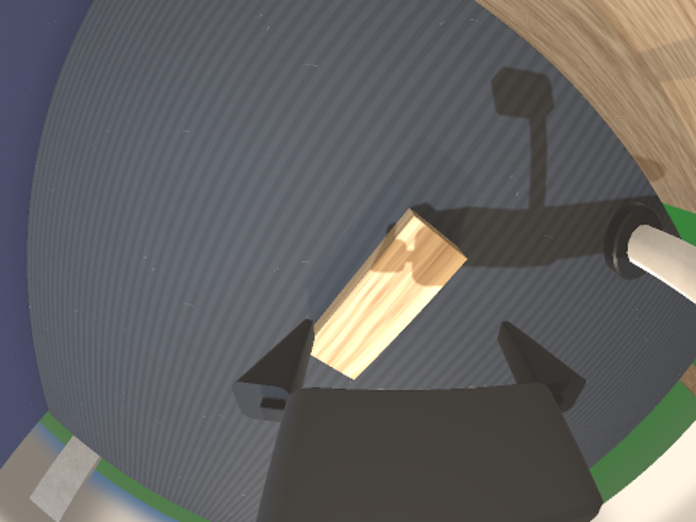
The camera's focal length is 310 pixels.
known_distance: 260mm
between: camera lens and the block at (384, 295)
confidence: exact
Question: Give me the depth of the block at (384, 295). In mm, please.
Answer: 260mm

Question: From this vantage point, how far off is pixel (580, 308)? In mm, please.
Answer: Roughly 289mm

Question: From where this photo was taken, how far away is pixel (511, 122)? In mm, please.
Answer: Roughly 234mm

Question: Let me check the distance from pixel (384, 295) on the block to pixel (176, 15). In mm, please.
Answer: Roughly 348mm

